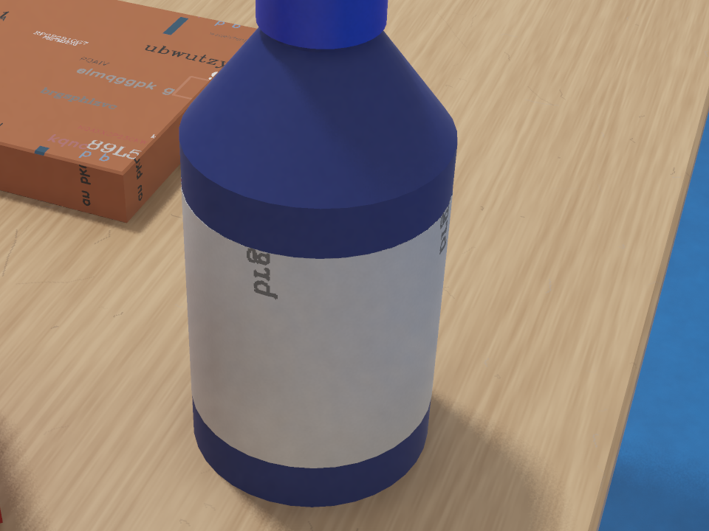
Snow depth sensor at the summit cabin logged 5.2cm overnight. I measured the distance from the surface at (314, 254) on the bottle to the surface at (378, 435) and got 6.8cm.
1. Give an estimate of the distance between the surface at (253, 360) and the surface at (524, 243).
The direct distance between the surface at (253, 360) and the surface at (524, 243) works out to 16.4cm.
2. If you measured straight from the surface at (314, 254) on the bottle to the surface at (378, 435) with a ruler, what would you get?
The straight-line distance between the surface at (314, 254) on the bottle and the surface at (378, 435) is 6.8cm.
